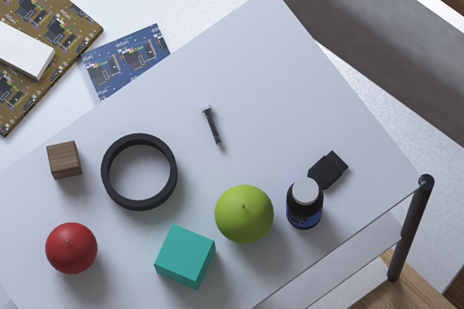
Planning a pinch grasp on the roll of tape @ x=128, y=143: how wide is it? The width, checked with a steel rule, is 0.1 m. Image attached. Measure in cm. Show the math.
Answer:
Actual size = 10.0 cm (from the question)
Answer: 10.0 cm
